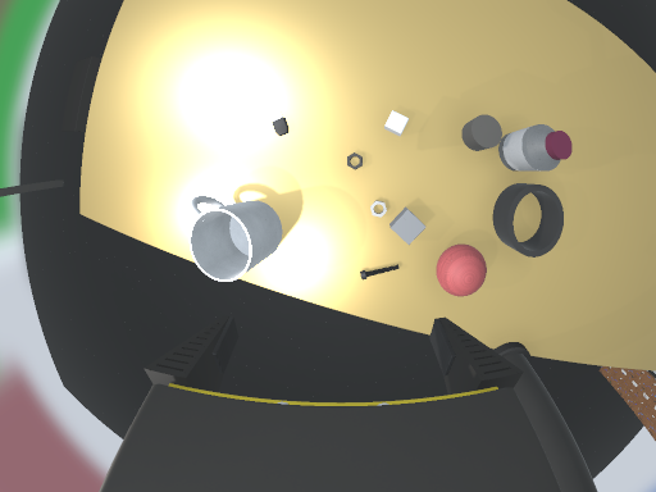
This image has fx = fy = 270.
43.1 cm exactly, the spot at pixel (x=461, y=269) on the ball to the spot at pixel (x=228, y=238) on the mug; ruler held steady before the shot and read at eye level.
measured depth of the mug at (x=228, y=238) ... 52.3 cm
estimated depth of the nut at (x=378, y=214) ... 46.3 cm
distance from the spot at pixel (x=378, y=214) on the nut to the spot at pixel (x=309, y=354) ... 187.8 cm
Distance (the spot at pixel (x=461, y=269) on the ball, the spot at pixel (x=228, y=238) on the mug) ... 43.1 cm
